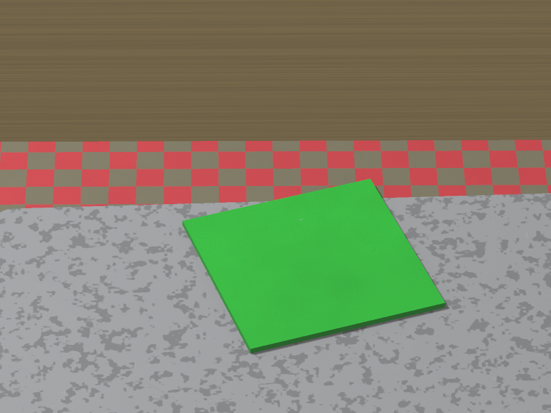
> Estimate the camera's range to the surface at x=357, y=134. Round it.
198 centimeters or so.
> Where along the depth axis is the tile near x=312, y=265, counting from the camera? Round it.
Roughly 144 centimeters.
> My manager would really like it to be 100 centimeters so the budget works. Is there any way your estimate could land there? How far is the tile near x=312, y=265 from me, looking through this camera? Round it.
About 144 centimeters.
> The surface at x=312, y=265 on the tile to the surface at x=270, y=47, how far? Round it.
Just about 50 centimeters.
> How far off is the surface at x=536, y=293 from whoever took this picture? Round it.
144 centimeters, roughly.
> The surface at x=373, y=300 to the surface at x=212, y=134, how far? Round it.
Roughly 56 centimeters.
